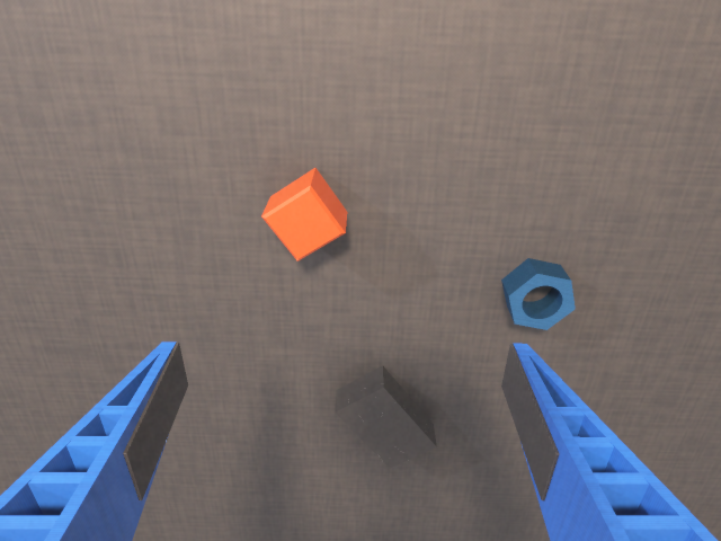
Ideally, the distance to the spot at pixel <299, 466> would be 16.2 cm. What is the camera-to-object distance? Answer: Somewhere near 35.5 cm.
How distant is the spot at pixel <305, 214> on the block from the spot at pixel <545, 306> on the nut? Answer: The distance is about 14.2 cm.
